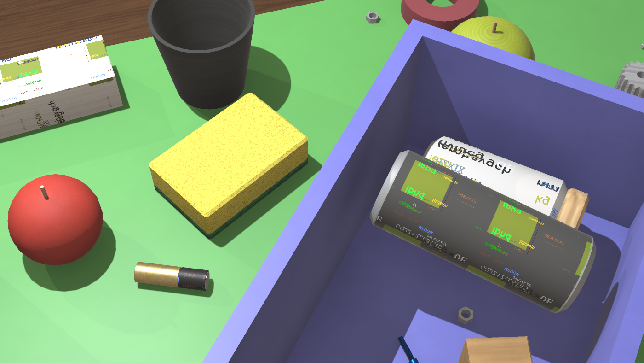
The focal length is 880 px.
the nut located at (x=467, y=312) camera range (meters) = 0.598
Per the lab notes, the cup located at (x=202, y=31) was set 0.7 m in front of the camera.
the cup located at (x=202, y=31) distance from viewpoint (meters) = 0.7
